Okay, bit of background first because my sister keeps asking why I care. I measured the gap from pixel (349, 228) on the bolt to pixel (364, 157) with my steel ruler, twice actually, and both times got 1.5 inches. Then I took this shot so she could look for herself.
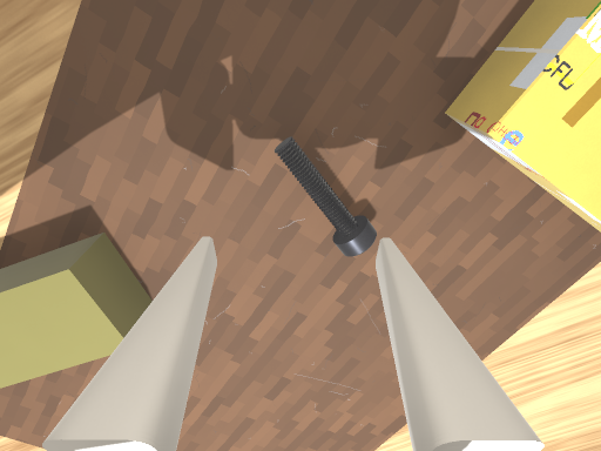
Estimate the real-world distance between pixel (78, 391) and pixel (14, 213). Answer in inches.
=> 5.7 inches
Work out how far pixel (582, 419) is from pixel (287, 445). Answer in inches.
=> 9.7 inches
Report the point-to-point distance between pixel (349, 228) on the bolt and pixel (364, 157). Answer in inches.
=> 1.5 inches
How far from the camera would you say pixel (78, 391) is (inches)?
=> 10.5 inches
